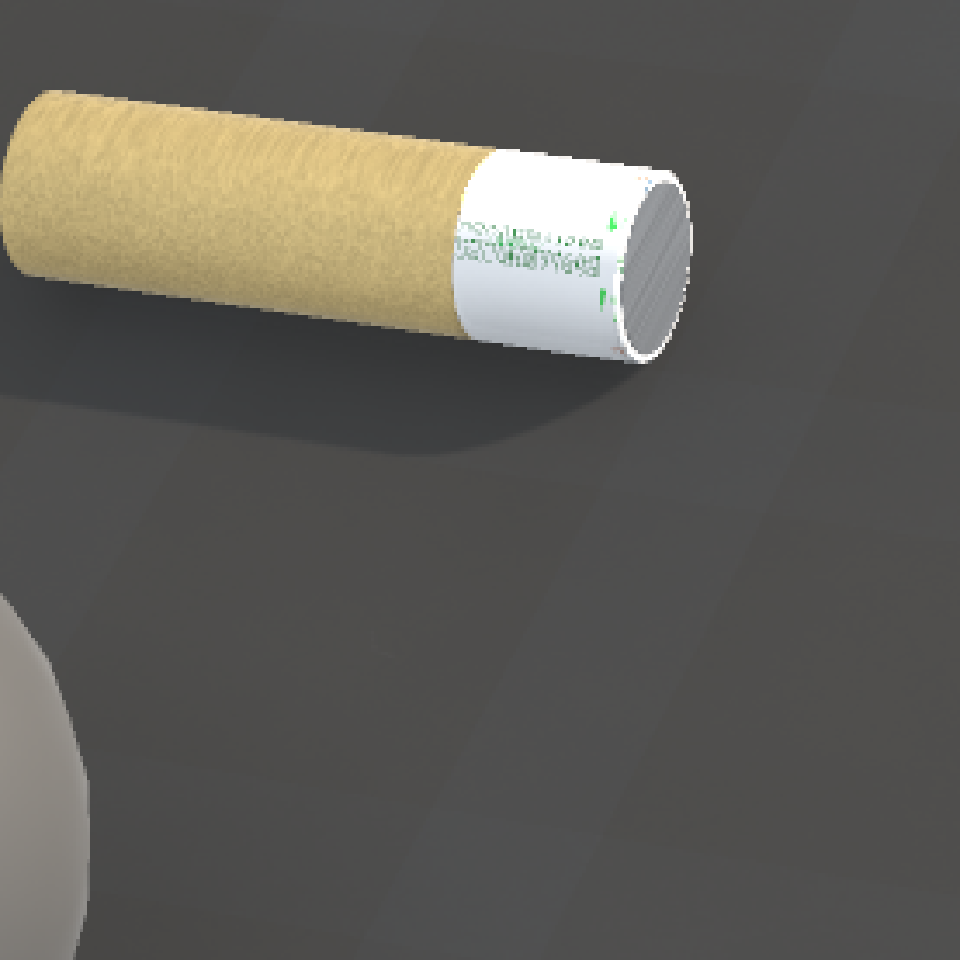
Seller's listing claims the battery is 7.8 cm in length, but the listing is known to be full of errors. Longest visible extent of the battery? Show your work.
Distance from the camera ≈ 72.8 cm
Endpoints: (5, 174), (688, 272)
Size in the image = √((688 - 5)² + (272 - 174)²) = 690 px
Focal length ≈ 7640 px
True size = distance from the camera · size in the image / focal length = 72.8 · 690 / 7640 = 6.6 cm
